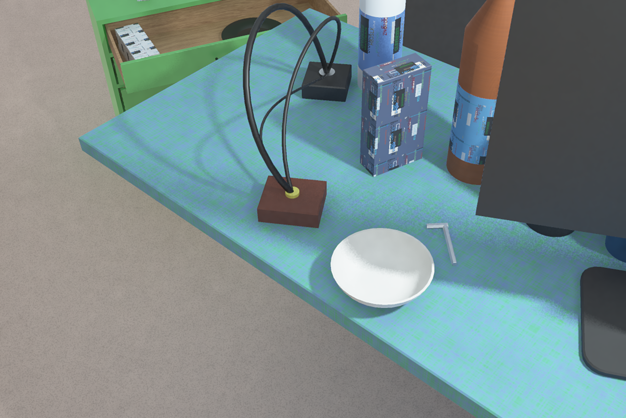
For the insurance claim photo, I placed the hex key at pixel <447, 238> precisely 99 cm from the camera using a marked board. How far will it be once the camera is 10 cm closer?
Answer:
That comes to 89 cm.
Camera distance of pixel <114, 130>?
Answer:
The camera is 119.9 cm from pixel <114, 130>.
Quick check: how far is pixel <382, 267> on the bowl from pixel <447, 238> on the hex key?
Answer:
10.6 cm
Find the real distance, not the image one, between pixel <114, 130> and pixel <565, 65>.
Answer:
I get 77.9 cm.
